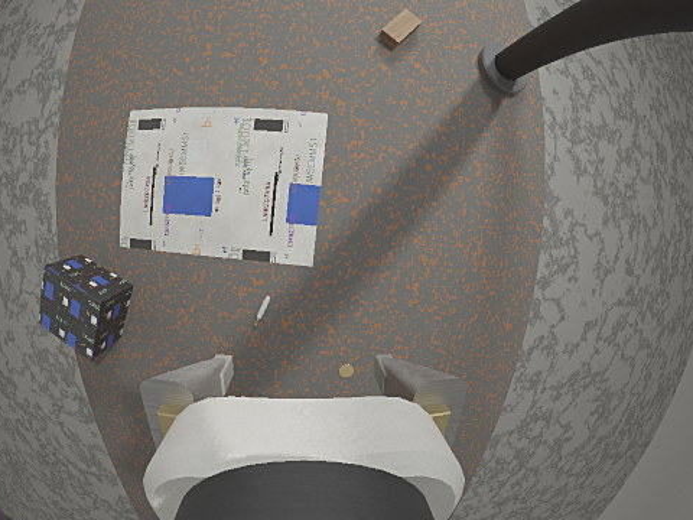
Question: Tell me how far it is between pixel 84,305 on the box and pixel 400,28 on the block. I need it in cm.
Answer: 58.1 cm.

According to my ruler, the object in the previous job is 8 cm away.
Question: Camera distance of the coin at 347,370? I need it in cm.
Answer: 46 cm.

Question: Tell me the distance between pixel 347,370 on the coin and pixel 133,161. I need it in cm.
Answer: 45.2 cm.

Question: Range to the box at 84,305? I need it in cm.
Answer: 30.6 cm.

